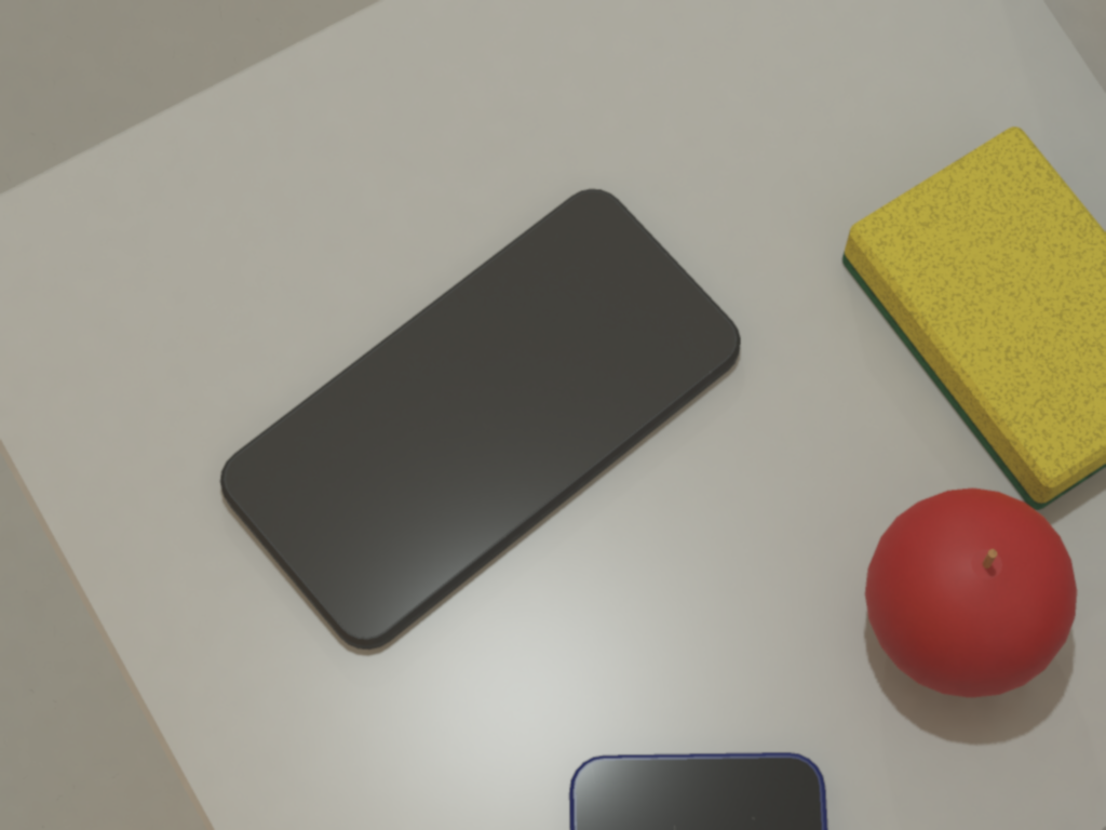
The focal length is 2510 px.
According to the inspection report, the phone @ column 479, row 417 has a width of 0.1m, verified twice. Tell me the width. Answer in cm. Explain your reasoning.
Actual span = 10.0 cm (from the question)
So the width is 10.0 cm.
